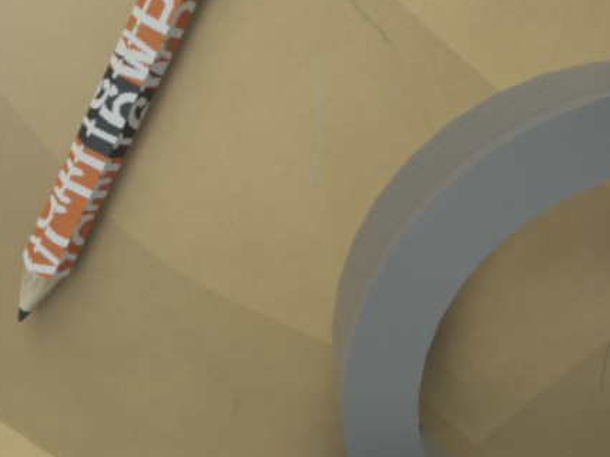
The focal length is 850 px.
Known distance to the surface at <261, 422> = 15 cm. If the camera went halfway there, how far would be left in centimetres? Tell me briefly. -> That would be 7.5 cm.
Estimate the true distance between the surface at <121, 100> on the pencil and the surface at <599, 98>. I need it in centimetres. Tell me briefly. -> 6.6 cm
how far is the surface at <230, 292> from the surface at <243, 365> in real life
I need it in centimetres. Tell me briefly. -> 1.4 cm
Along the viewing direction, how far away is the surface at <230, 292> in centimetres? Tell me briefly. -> It's 14.2 cm away.
